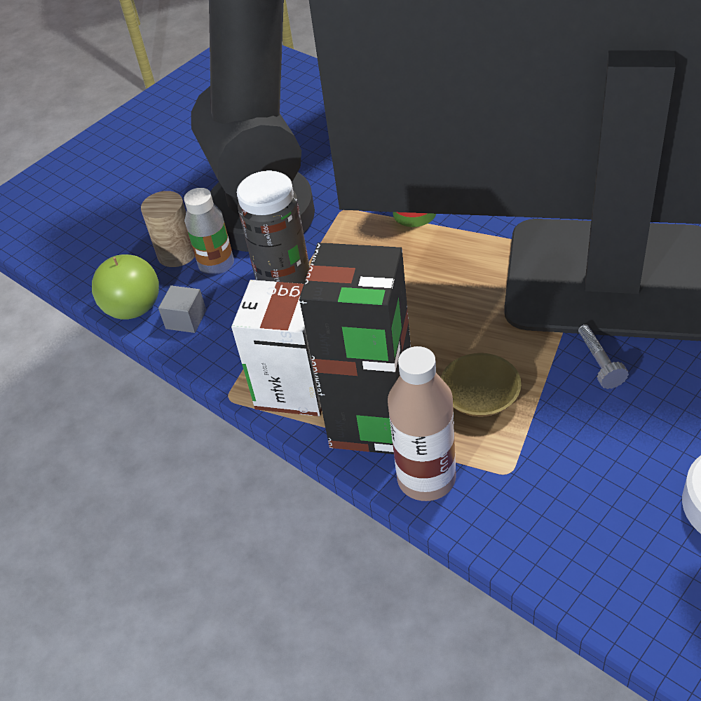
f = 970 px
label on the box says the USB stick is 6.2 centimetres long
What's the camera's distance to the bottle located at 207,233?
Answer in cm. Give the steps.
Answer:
Real size ≈ 10.4 cm
Endpoints: (195, 188), (219, 273)
Size in pixels = √((219 - 195)² + (273 - 188)²) = 88 px
Depth = focal length × real size / size in pixels = 970 × 10.4 / 88 = 114.6 cm
